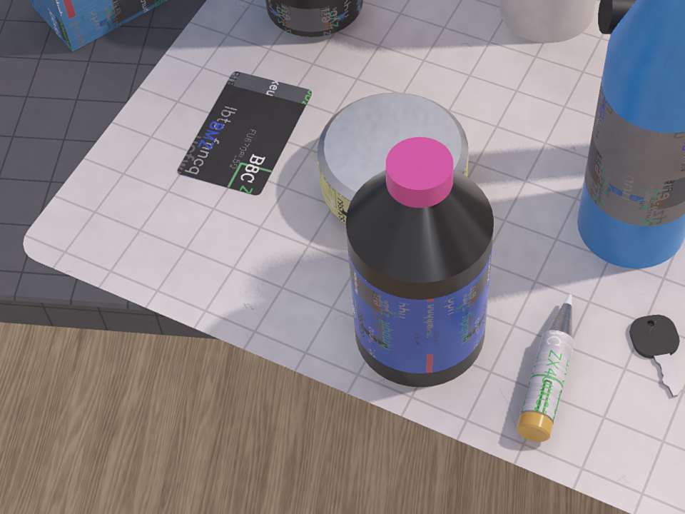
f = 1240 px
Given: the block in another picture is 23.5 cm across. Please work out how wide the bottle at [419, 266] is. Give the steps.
Distance from the camera ≈ 58.6 cm
Edges: (349, 262), (490, 262)
Size in the image = 490 − 349 = 141 px
True size = distance from the camera × size in the image / focal length = 58.6 × 141 / 1240 = 6.7 cm
